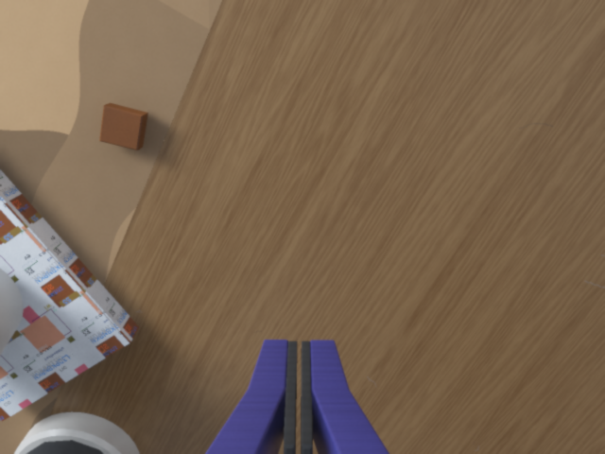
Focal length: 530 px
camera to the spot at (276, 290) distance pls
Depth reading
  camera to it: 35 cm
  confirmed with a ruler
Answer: 35 cm
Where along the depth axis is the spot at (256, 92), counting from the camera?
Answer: 30.5 cm
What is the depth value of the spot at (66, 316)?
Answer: 33.8 cm
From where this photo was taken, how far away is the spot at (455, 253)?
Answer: 33.8 cm
